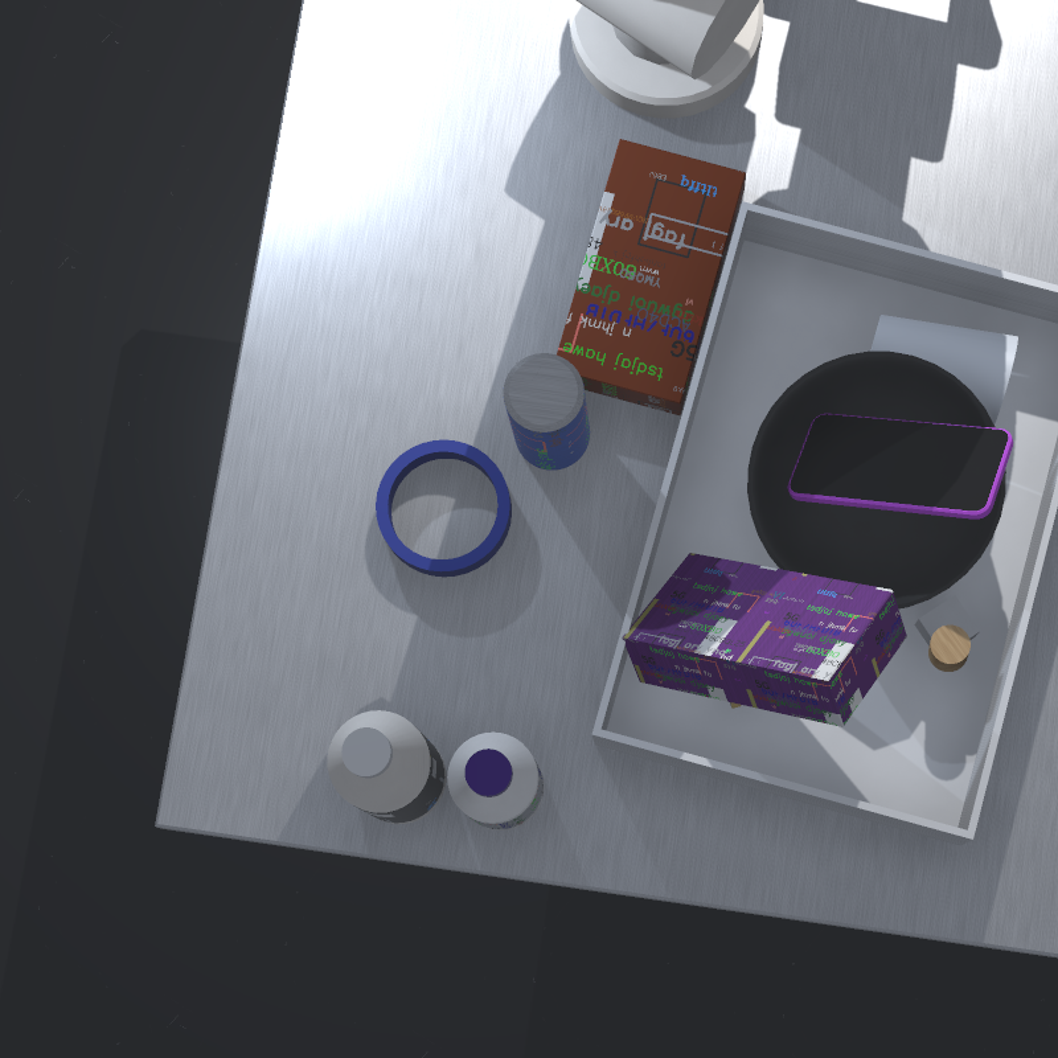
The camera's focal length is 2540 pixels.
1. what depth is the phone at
1.7 meters
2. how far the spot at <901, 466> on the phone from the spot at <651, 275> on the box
0.23 meters
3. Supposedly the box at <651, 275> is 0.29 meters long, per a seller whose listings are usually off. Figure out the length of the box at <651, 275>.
0.18 meters
